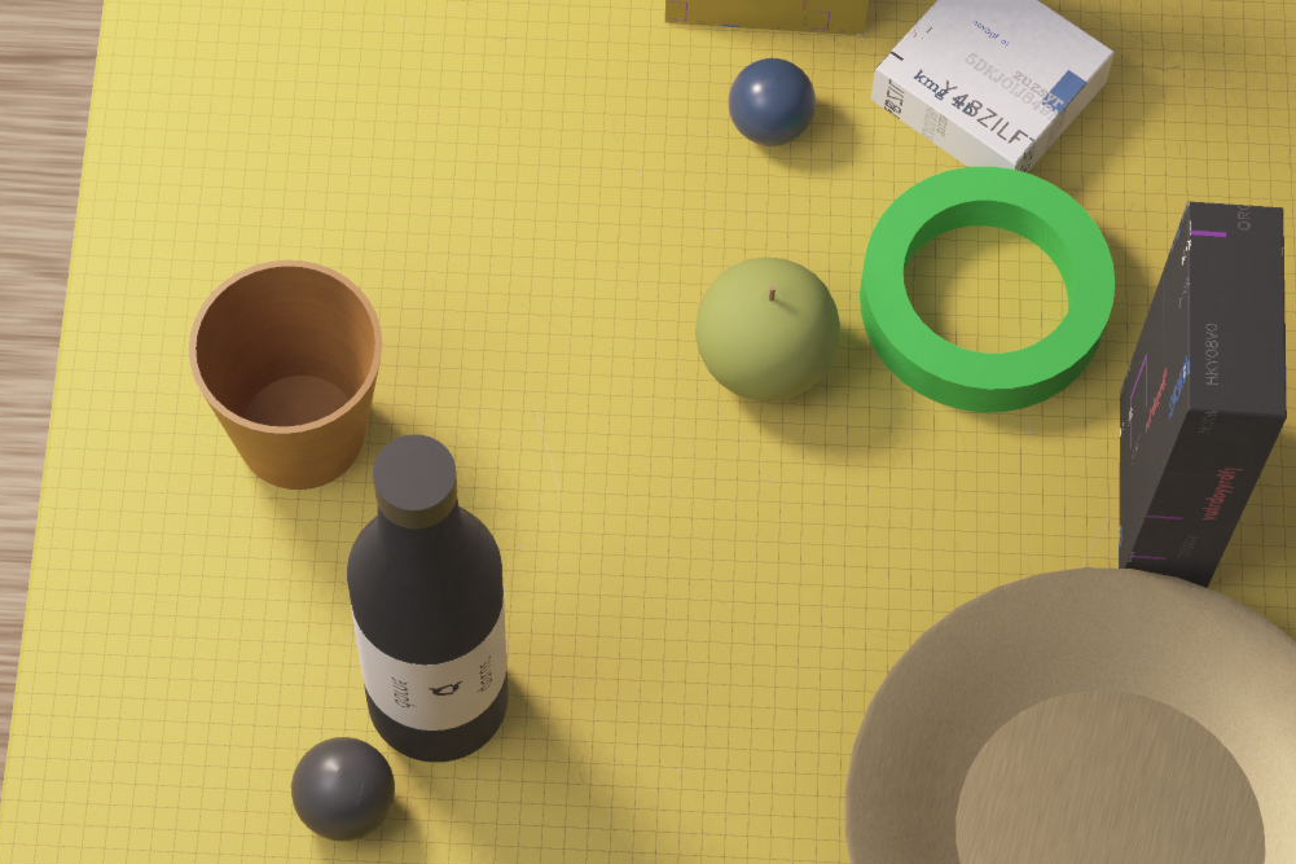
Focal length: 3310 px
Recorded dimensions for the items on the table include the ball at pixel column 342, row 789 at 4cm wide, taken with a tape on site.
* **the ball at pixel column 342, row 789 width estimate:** 4cm
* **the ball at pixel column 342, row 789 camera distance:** 129cm
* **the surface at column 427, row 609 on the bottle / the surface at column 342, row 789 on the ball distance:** 12cm
